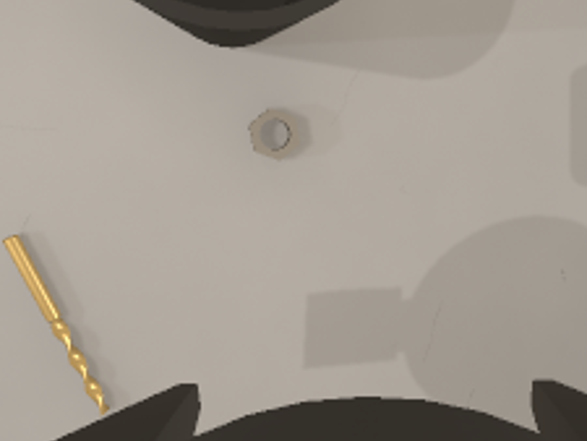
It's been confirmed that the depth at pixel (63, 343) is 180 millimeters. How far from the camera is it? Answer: 180 millimeters
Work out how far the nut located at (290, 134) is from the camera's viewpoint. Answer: 172 millimeters
